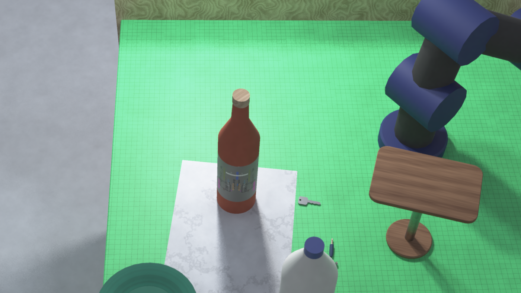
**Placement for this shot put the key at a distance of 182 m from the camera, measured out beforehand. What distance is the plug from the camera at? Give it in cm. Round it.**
175 centimetres

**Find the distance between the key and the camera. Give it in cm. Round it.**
About 182 centimetres, going by the photo. Is 182 m a typo?

